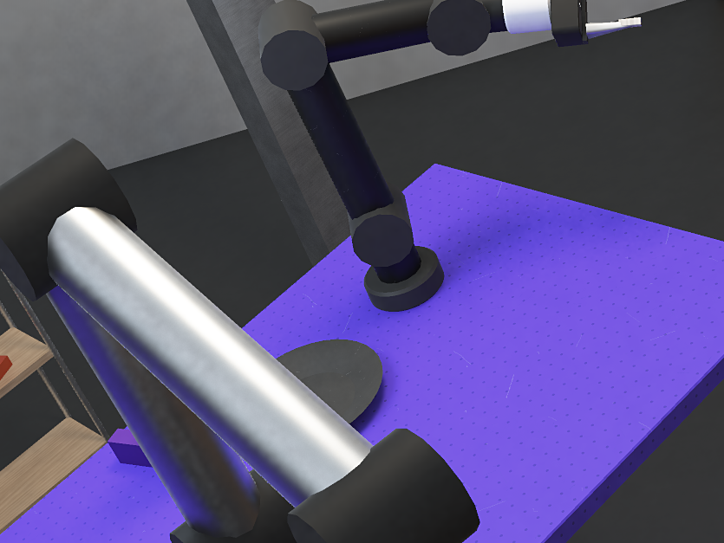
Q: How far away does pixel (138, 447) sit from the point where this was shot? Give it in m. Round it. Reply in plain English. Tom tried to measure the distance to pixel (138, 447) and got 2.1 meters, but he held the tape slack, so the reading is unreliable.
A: Pixel (138, 447) sits 2.3 meters from the camera.
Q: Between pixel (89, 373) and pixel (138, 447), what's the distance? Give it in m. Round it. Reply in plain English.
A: Straight-line distance, pixel (89, 373) to pixel (138, 447): 1.9 meters.
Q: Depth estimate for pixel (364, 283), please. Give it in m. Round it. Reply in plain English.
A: The z-distance from the camera to pixel (364, 283) is 2.4 meters.
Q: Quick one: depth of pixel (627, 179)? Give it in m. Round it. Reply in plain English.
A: Along the camera's viewing axis, pixel (627, 179) is 4 meters out.
